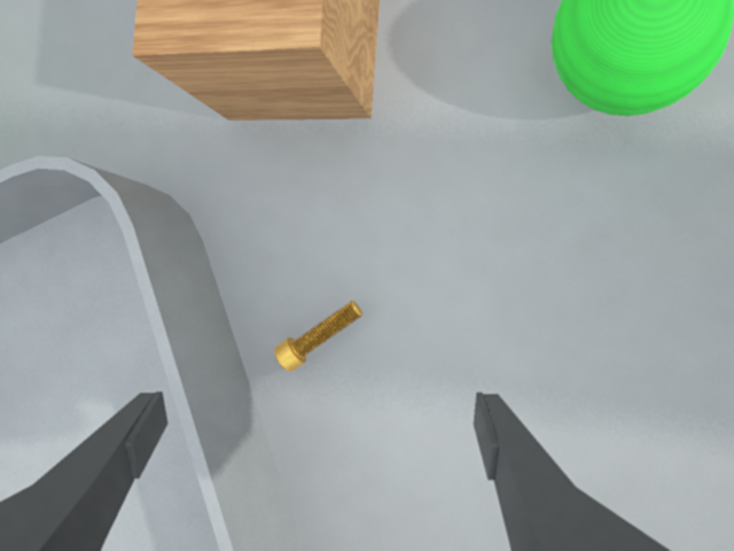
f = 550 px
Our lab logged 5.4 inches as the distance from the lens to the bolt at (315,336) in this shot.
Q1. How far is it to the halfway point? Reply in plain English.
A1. That comes to 2.7 inches.

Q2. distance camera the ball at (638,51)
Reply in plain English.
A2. The depth is 3.9 inches.

